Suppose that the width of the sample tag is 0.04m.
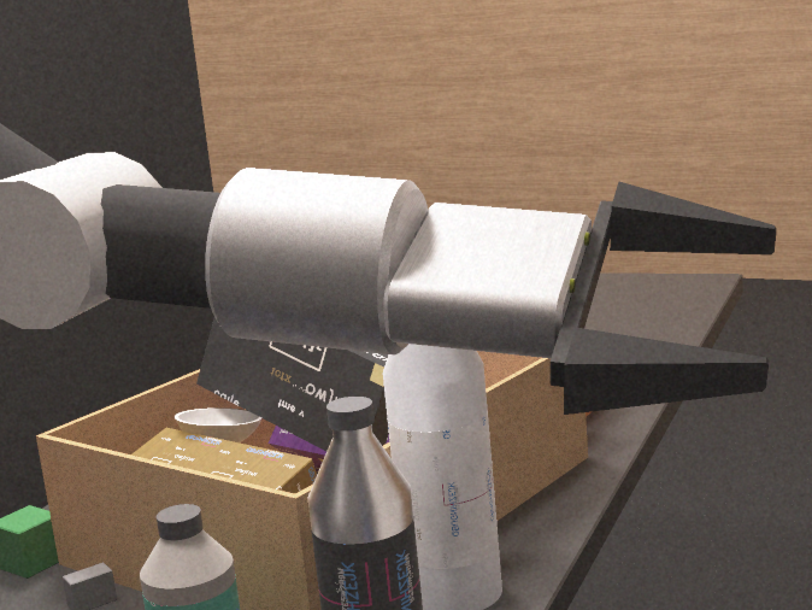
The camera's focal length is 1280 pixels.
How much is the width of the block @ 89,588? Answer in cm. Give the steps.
Distance from the camera ≈ 103.2 cm
Edge pixels: (67, 596), (114, 580)
Size in pixels = sqrt((114 - 67)^2 + (596 - 580)^2) = 50 px
Actual size = distance from the camera * size in pixels / focal length = 103.2 * 50 / 1280 = 4.0 cm
